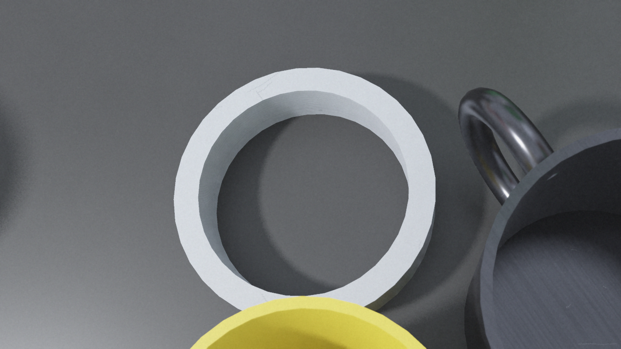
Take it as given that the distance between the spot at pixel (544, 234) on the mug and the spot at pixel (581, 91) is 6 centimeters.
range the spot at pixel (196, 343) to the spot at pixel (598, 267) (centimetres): 15
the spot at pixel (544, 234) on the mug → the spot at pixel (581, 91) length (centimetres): 6
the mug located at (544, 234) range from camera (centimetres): 26
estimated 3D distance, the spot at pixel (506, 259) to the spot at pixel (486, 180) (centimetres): 3
